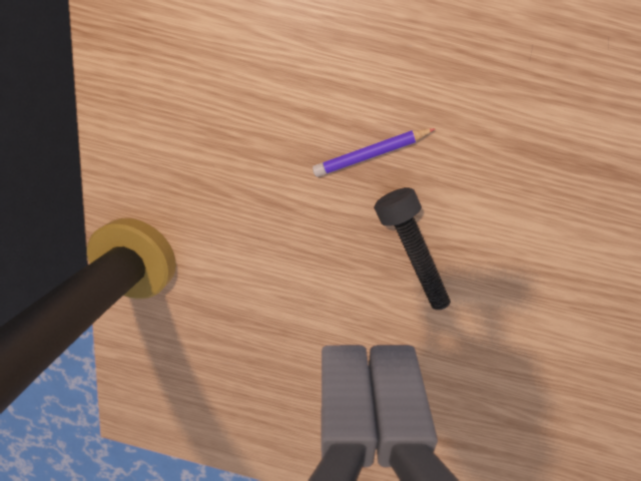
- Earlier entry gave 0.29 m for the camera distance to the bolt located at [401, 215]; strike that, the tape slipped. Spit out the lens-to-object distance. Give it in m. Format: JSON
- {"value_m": 0.299}
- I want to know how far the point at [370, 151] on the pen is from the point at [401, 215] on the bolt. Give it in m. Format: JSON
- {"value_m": 0.061}
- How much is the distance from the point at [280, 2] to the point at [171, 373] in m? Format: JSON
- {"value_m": 0.434}
